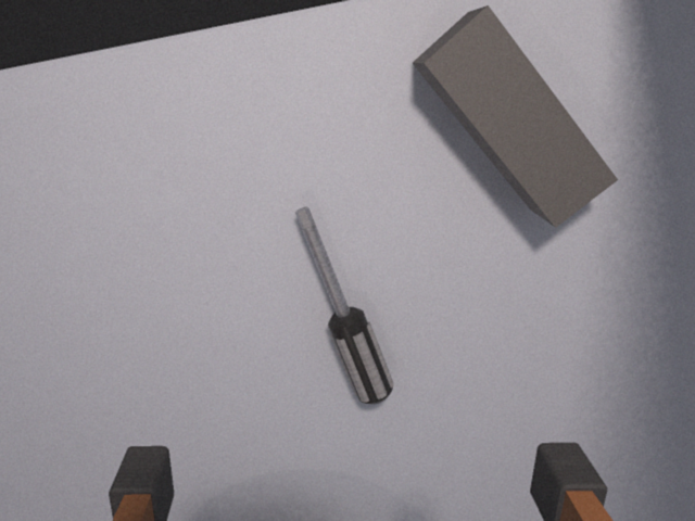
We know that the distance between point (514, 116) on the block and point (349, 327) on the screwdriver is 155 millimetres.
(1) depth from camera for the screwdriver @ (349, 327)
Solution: The camera is 362 millimetres from the screwdriver @ (349, 327).
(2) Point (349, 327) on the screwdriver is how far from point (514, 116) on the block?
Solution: It comes to 155 millimetres.
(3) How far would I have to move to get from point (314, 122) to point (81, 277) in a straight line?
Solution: Straight line: 184 millimetres.
